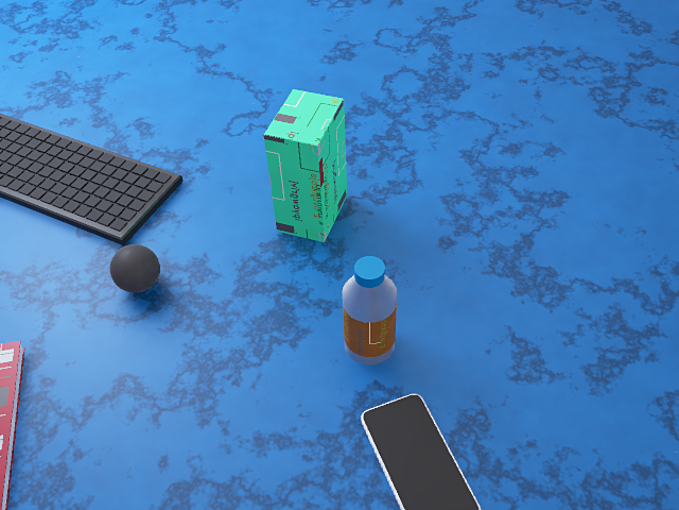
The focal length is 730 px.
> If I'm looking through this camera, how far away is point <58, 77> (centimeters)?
116.6 cm
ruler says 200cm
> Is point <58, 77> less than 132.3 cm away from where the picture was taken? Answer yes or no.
no
